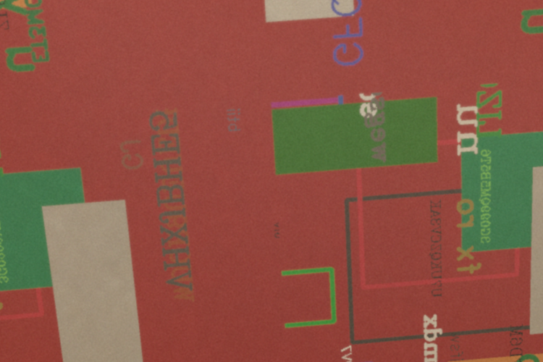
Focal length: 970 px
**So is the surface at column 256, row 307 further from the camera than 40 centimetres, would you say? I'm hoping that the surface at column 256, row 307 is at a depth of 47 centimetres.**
No

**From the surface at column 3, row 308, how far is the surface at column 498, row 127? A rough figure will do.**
~14 centimetres

